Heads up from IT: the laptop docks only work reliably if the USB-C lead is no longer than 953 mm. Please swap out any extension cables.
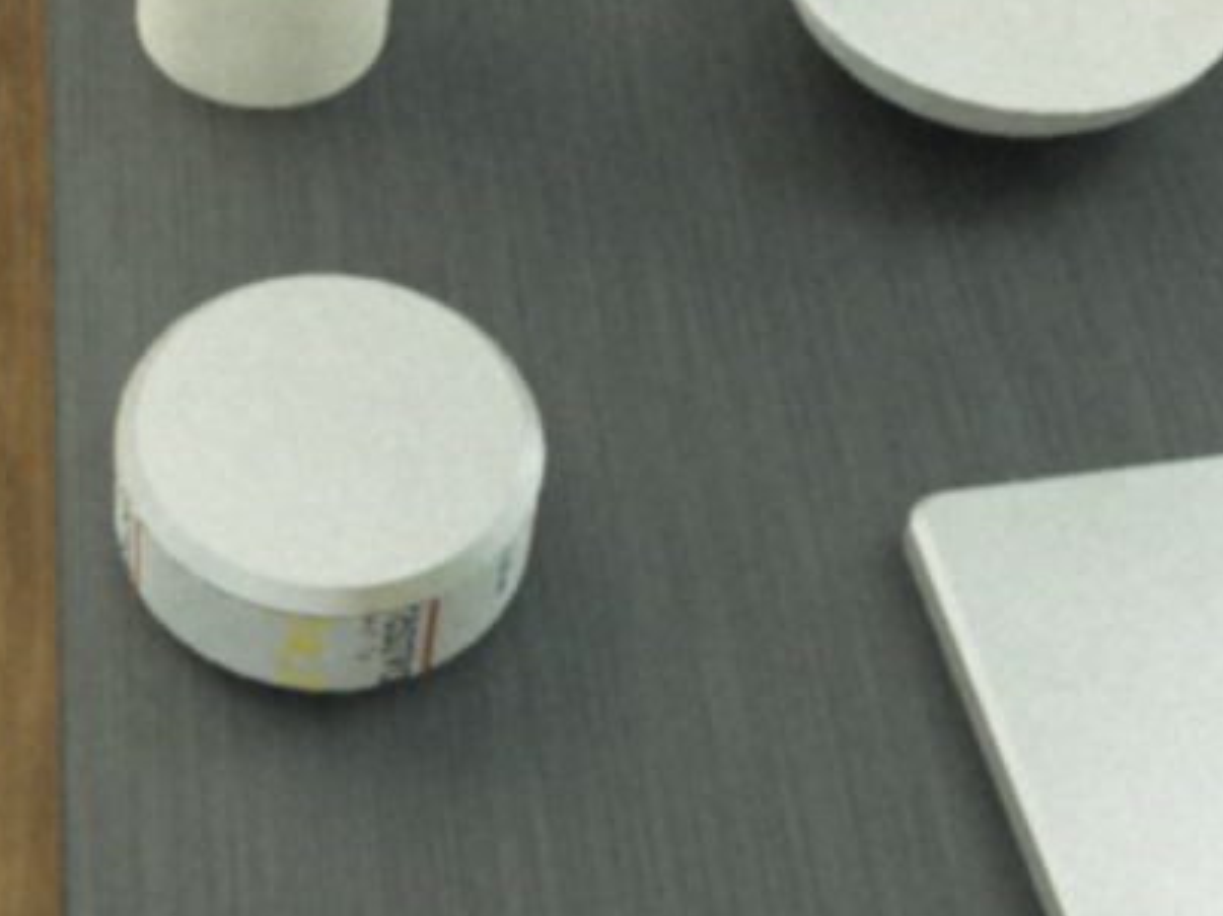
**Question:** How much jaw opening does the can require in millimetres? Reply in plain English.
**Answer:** Roughly 82 mm.

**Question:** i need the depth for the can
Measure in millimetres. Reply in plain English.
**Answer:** The depth is 520 mm.

